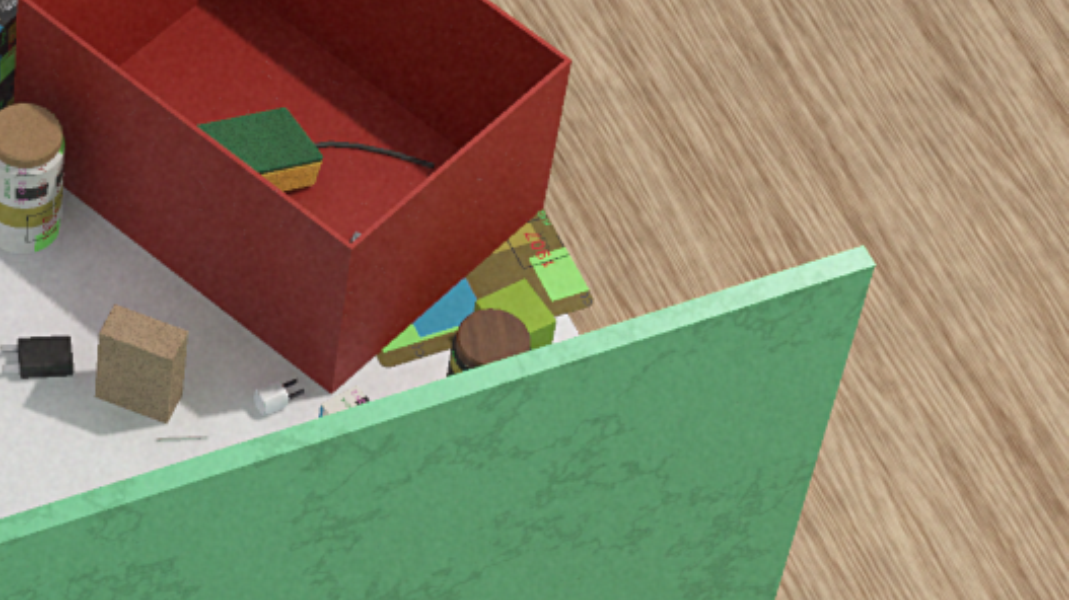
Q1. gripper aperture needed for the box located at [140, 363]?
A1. Approximately 0.08 metres

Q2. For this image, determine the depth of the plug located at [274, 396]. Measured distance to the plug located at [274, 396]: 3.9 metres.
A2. 3.9 metres

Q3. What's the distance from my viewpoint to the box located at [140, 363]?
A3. Approximately 3.84 metres

